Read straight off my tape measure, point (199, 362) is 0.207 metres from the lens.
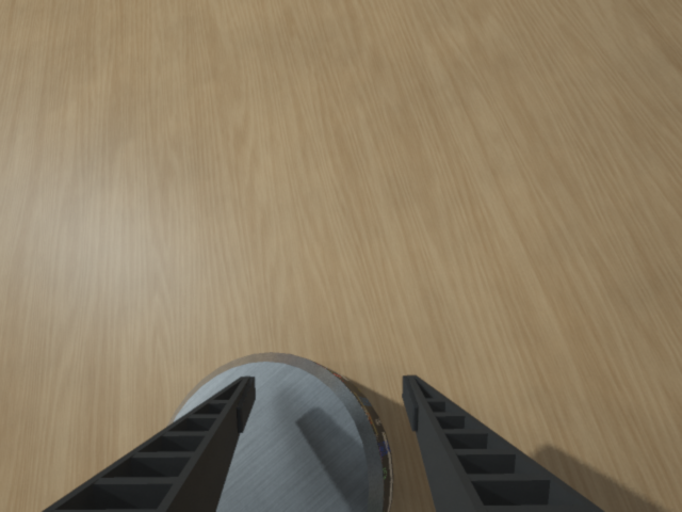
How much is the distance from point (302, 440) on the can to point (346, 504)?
The distance from point (302, 440) on the can to point (346, 504) is 0.025 metres.
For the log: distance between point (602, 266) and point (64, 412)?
A straight line from point (602, 266) to point (64, 412) would be 0.275 metres long.
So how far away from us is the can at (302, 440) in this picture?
In camera coordinates, the can at (302, 440) has a depth of 0.145 metres.
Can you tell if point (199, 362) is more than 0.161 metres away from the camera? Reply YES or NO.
YES
